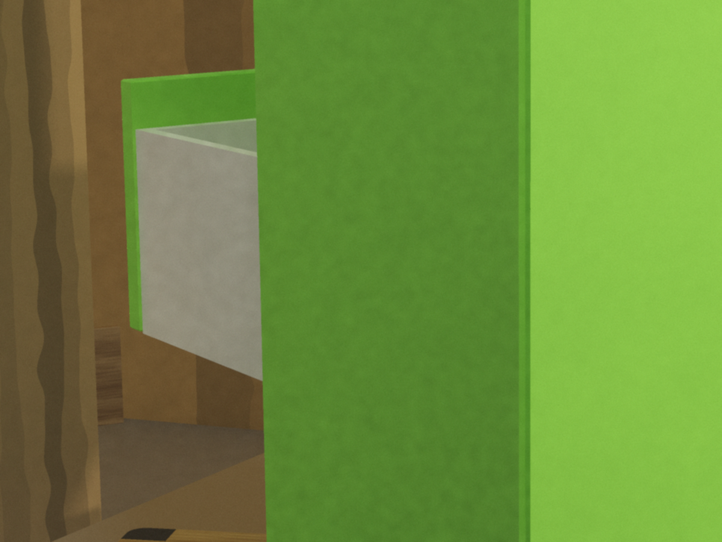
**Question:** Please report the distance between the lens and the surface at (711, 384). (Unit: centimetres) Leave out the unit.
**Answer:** 93.8

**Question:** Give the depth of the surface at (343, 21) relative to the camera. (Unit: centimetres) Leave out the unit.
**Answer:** 96.6

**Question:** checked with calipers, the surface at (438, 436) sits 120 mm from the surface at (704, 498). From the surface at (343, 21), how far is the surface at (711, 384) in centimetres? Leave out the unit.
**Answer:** 22.8

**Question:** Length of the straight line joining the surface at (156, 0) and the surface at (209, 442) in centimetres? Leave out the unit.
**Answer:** 90.9

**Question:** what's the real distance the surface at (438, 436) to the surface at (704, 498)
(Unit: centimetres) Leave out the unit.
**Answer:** 12

